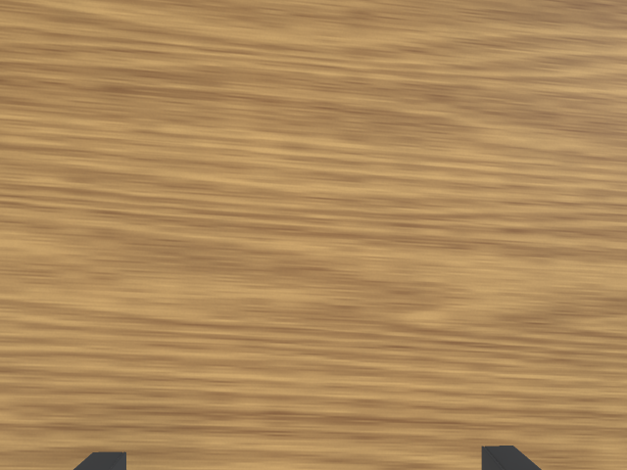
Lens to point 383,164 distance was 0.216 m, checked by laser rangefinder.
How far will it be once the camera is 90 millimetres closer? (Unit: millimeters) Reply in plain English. Going by the figure you gave, it's 126 millimetres.
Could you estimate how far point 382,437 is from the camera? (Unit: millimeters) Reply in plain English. The z-distance from the camera to point 382,437 is 214 millimetres.
